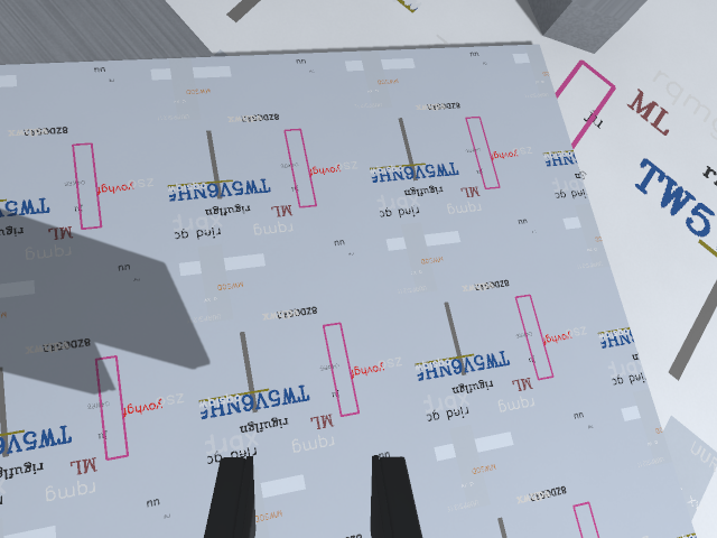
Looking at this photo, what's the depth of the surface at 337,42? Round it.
around 10 in
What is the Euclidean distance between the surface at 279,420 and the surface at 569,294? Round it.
around 4 in
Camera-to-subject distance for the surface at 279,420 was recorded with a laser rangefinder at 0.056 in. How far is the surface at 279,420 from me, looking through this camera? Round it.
0.056 in can't be right. It looks like about 8 in.
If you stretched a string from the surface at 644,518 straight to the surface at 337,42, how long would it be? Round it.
around 7 in
